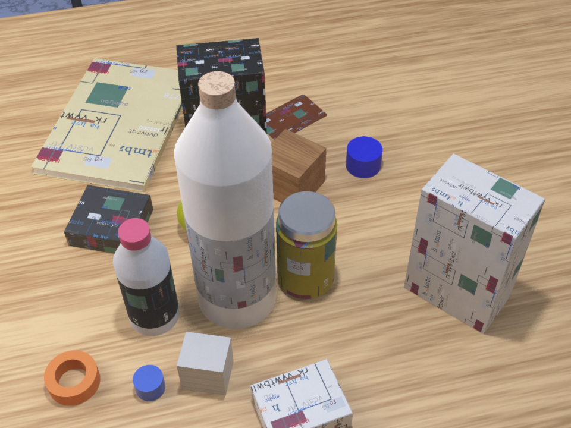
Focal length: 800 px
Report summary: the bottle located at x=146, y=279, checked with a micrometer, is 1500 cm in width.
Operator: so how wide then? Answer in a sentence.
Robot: About 5.3 cm, going by the photo. Is 1500 cm a typo?
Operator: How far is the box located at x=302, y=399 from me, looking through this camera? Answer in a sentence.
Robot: It's 78.9 cm away.
